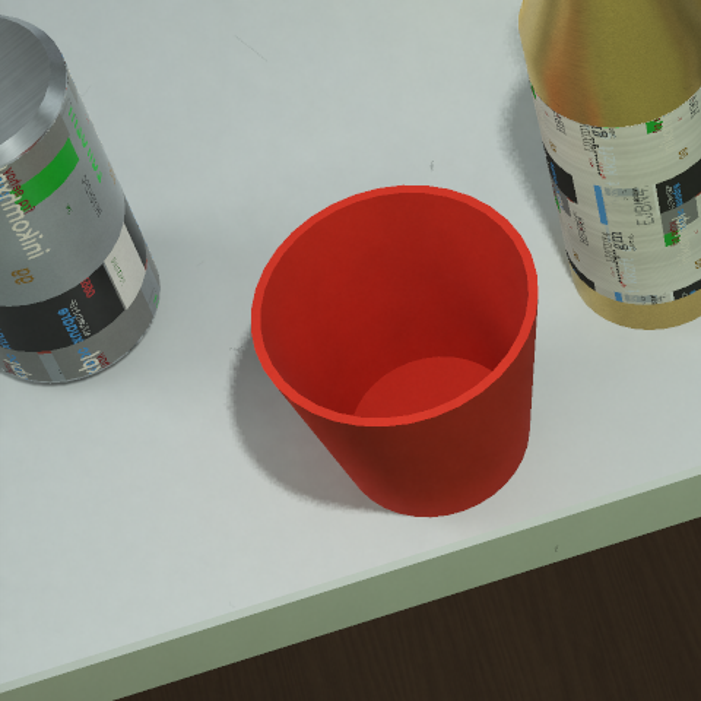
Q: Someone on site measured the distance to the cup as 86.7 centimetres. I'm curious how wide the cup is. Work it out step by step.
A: Distance from the camera ≈ 86.7 cm (as stated)
Edges: (252, 340), (533, 358)
Apparent size = √((533 − 252)² + (358 − 340)²) = 282 px
Focal length ≈ 2580 px
Actual size = distance from the camera × apparent size / focal length = 86.7 × 282 / 2580 = 9.5 cm
